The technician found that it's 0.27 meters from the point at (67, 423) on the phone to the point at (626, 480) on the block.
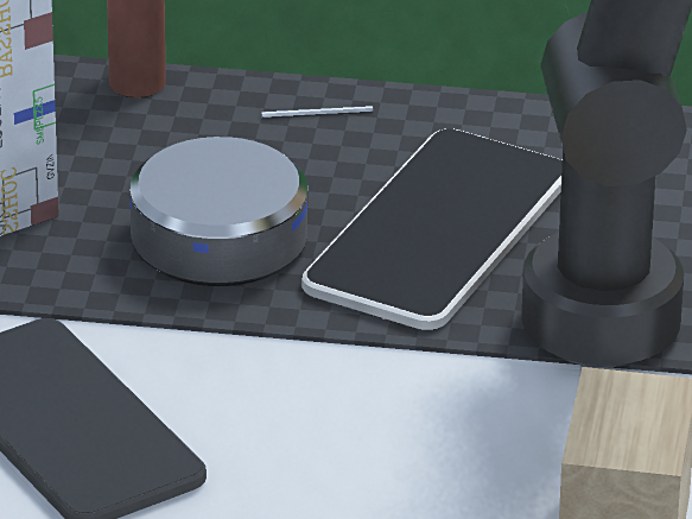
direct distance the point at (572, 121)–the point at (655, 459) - 0.17 meters
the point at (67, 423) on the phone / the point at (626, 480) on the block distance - 0.27 meters
